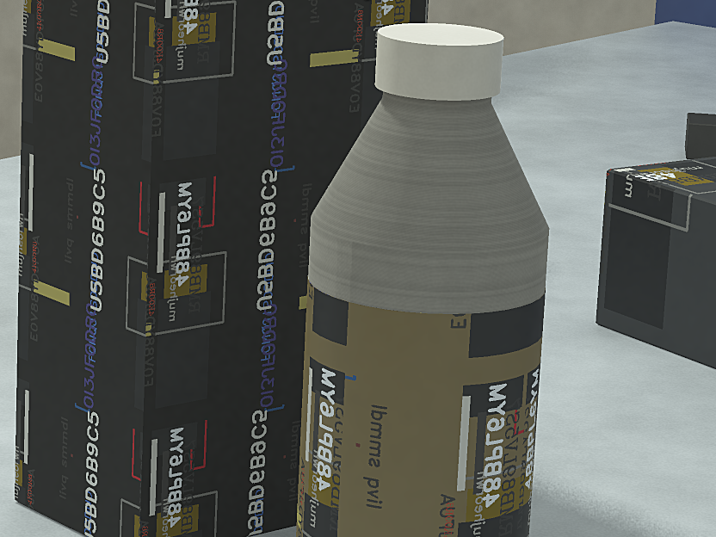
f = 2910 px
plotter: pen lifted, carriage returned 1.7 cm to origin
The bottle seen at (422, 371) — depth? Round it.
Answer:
68 cm.
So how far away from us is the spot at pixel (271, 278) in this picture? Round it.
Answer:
77 cm.
